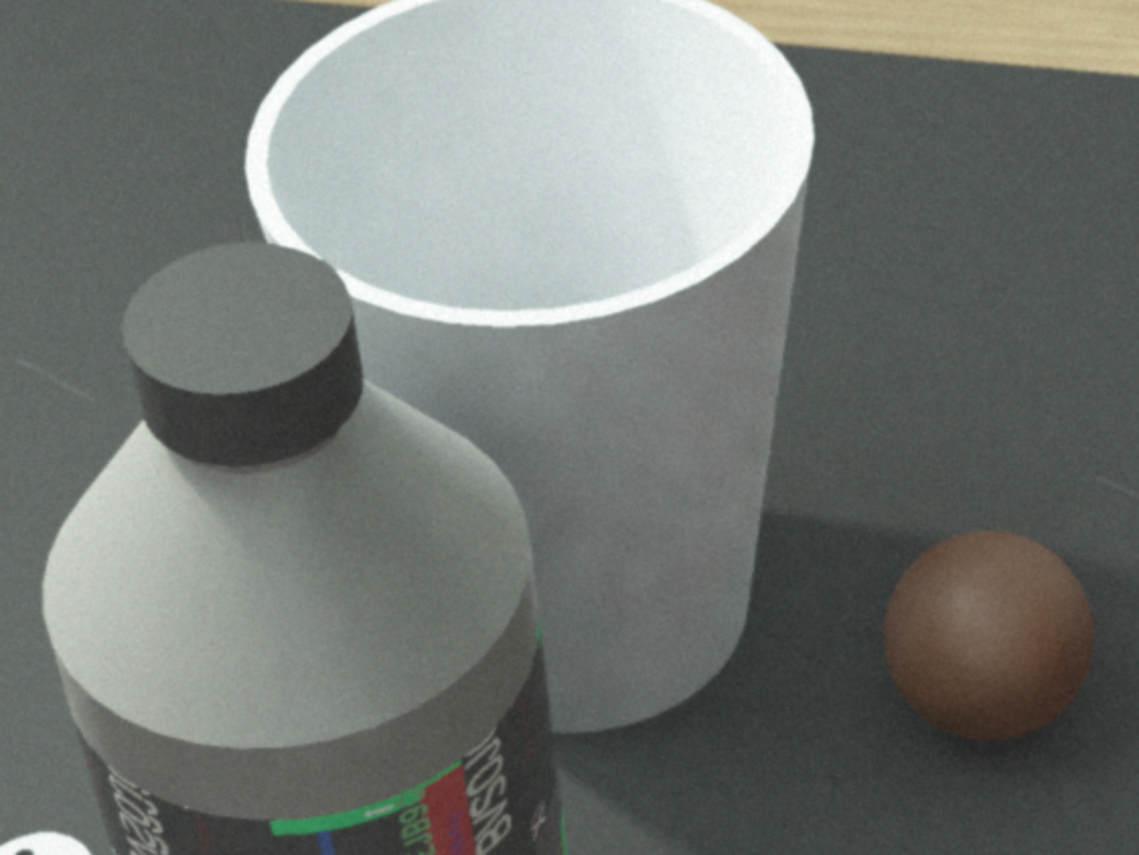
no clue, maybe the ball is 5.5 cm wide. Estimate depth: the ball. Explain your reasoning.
Actual span: about 3.6 cm
Endpoints: (895, 589), (1081, 683)
Span in the image = sqrt((1081 - 895)^2 + (683 - 589)^2) = 208 px
Focal length: about 3000 px
Depth = focal length * actual span / span in the image = 3000 * 3.6 / 208 = 51.9 cm
